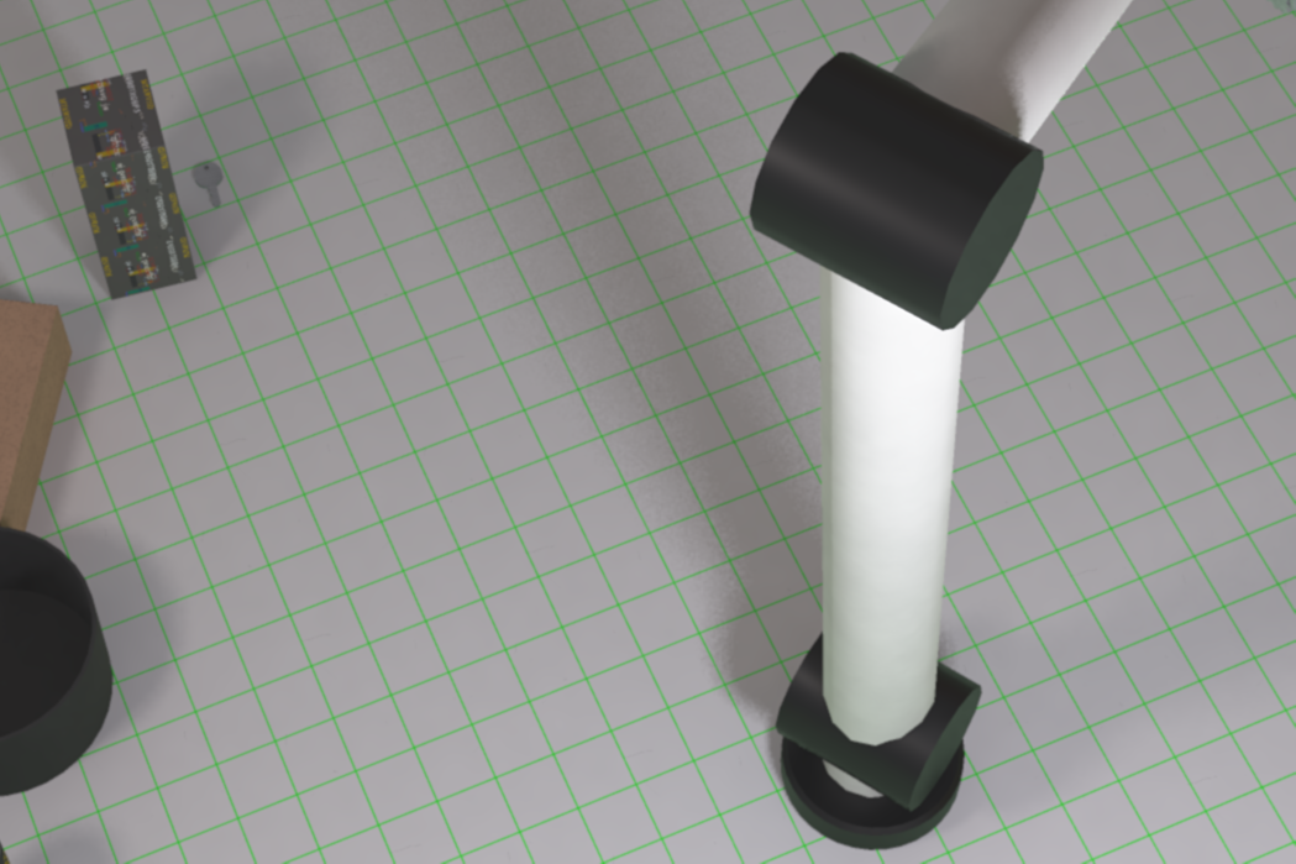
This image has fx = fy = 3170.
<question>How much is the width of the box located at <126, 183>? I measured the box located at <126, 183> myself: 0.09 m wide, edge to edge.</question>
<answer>0.09 m.</answer>
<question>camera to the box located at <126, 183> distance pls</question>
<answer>About 3.14 m.</answer>
